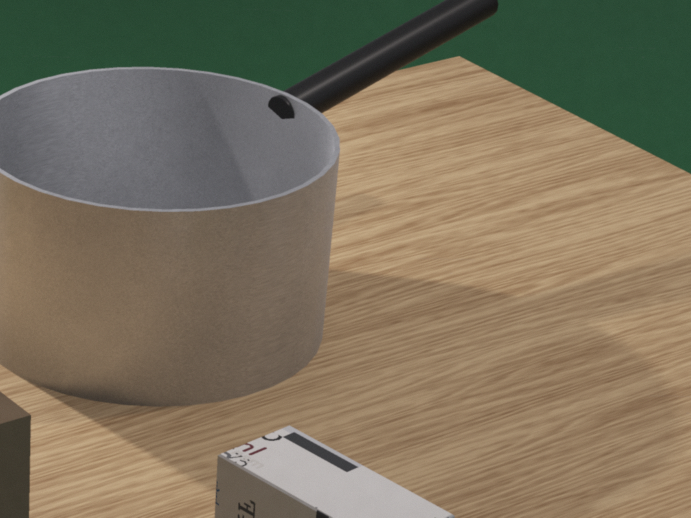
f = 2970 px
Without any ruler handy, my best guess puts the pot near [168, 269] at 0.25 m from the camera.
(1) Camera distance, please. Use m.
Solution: Roughly 1.54 m
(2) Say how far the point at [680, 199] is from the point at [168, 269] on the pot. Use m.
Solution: Roughly 0.45 m
